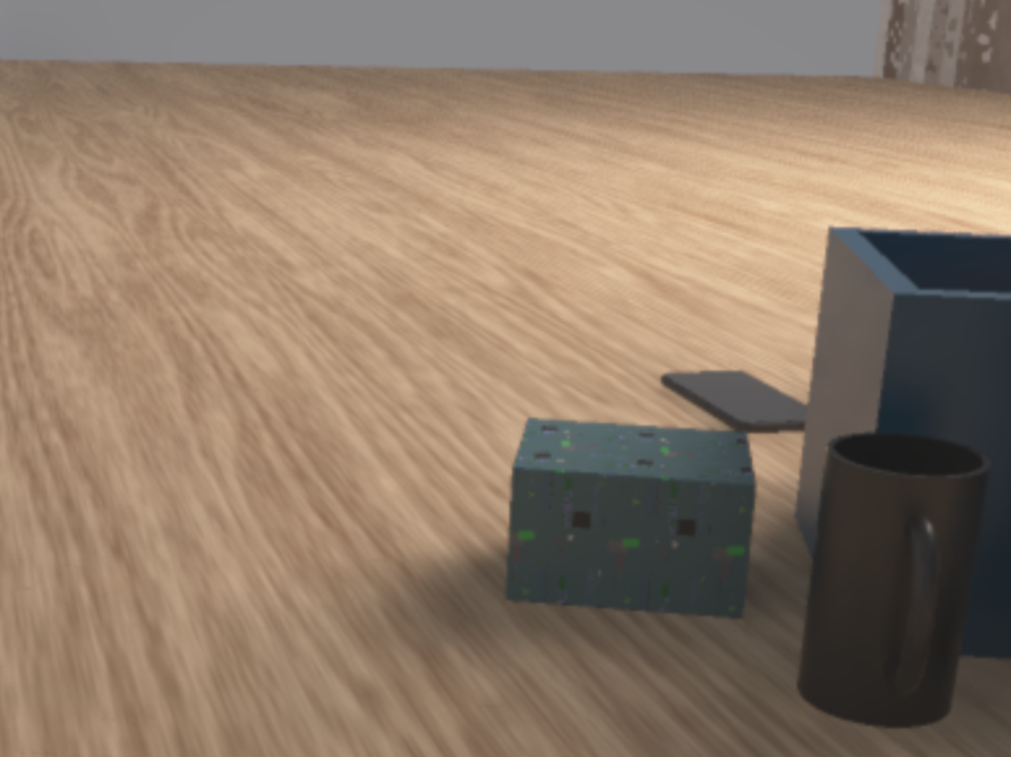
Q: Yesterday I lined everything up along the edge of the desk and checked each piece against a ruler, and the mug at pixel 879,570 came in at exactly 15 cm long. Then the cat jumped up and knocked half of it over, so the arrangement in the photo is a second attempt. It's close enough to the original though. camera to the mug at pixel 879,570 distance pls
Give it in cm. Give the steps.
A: Real size = 15.0 cm (as stated)
Endpoints: (869, 725), (911, 433)
Size in the image = √((911 - 869)² + (725 - 433)²) = 295 px
Focal length ≈ 1580 px
Depth = focal length × real size / size in the image = 1580 × 15.0 / 295 = 80.3 cm
